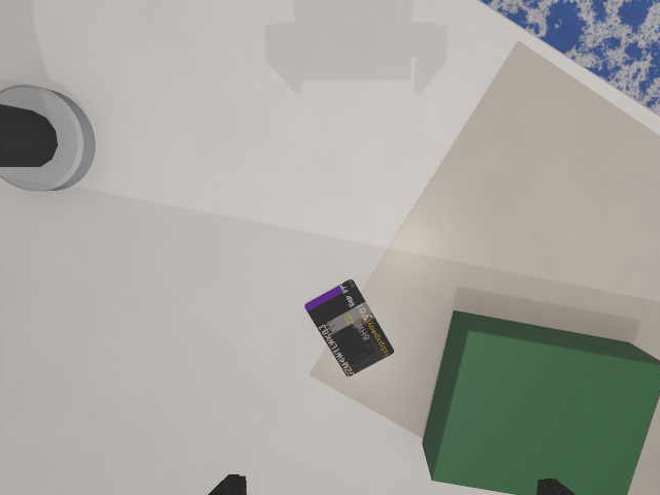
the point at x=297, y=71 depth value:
0.38 meters
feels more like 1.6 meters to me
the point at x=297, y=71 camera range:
0.38 meters
